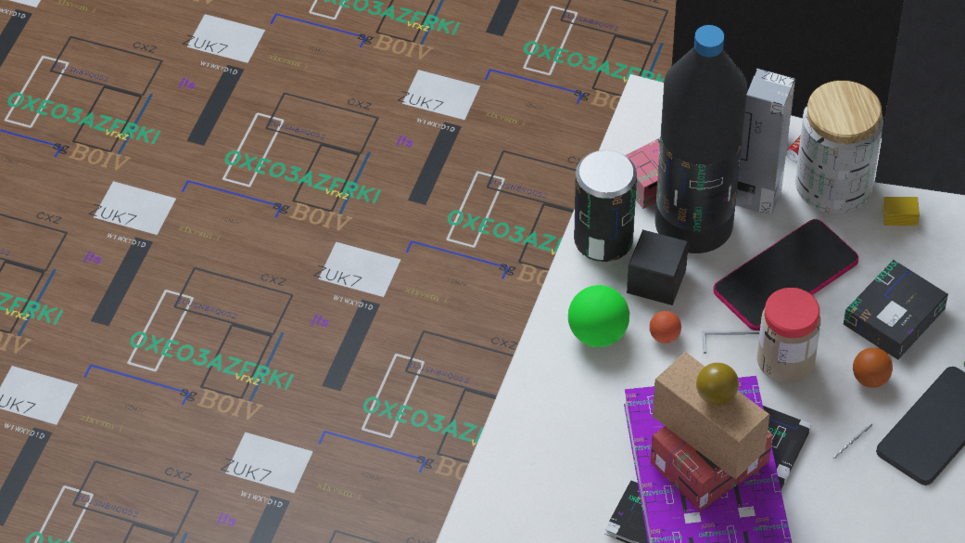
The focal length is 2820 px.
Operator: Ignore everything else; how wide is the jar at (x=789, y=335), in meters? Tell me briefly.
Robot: Looks like 0.06 m.
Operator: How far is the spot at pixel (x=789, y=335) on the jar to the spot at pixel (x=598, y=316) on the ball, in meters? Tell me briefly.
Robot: About 0.21 m, straight-line.
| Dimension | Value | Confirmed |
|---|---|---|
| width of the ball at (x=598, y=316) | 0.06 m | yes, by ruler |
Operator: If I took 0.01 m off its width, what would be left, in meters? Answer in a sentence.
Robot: That would be 0.05 m.
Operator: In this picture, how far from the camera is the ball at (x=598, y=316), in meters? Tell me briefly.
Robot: 2.8 m.
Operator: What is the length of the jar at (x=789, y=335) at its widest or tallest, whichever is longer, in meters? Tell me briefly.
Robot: 0.1 m.
